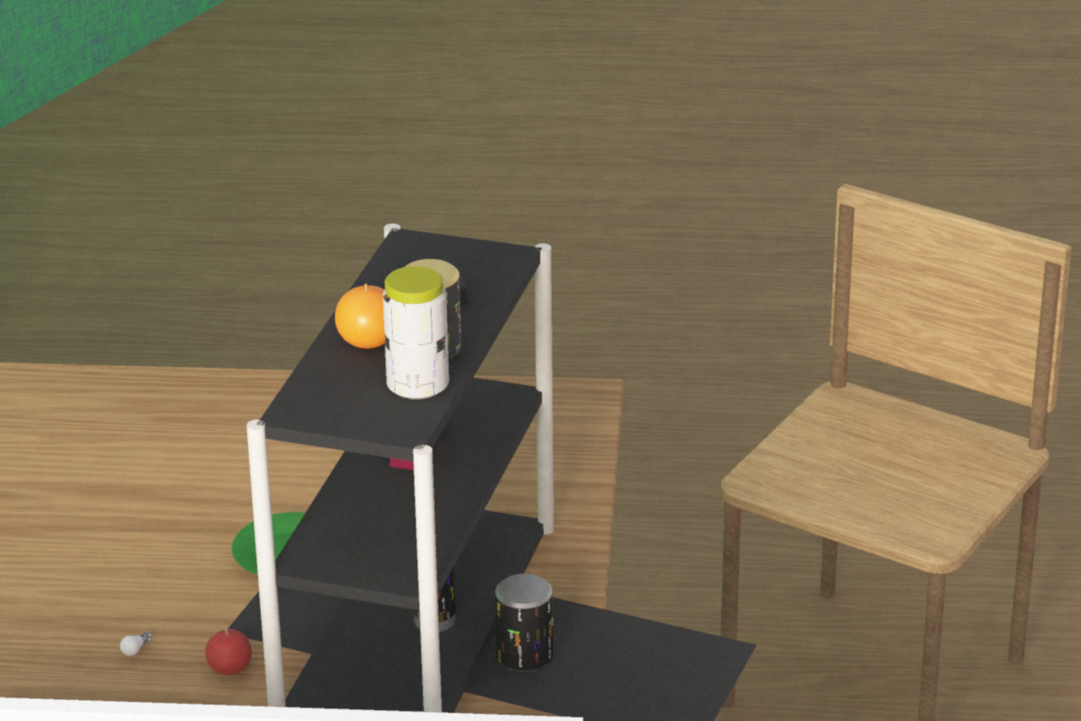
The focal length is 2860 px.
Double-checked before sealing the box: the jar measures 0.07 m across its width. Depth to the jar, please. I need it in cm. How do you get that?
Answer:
Physical size = 7.0 cm (as stated)
Opposite edges: (384, 334), (447, 331)
Size in pixels = sqrt((447 - 384)**2 + (334 - 331)**2) = 63 px
Depth = focal length * physical size / size in pixels = 2860 * 7.0 / 63 = 317.8 cm
